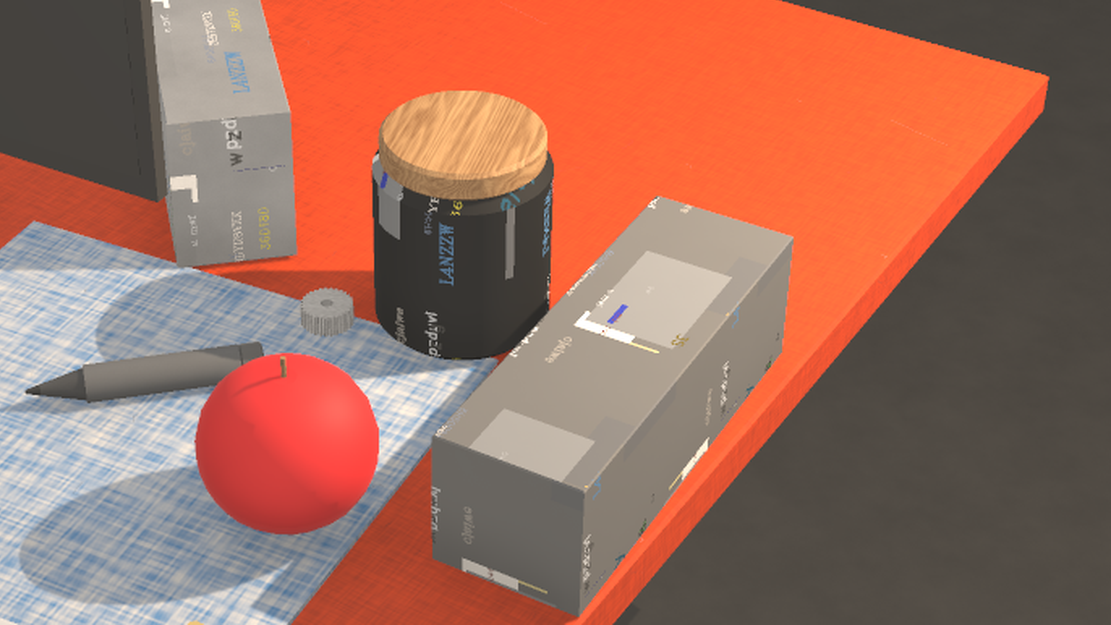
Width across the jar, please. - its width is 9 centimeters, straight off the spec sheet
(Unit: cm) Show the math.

Actual size = 9.0 cm (as stated)
So the width is 9.0 cm.
